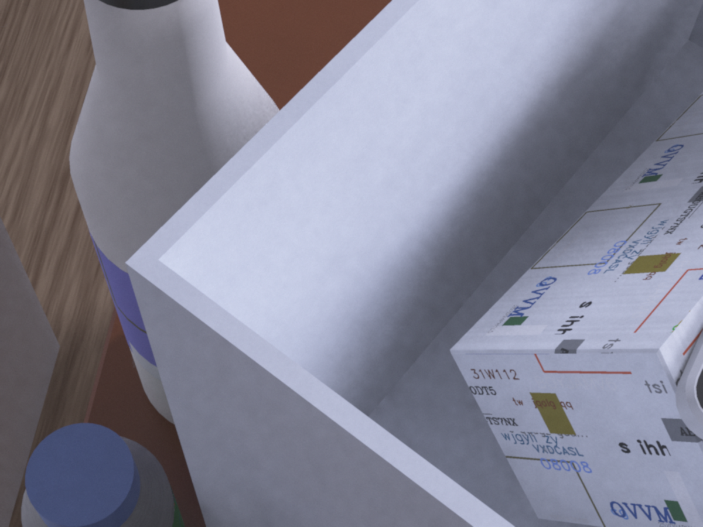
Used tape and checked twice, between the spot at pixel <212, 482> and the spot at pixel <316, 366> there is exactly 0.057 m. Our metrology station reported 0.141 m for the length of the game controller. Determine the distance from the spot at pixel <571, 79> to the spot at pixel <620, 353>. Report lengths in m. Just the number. 0.14
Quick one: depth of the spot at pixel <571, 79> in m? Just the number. 0.453
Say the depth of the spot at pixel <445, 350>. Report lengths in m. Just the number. 0.514
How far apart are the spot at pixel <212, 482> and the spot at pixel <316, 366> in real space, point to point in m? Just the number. 0.057
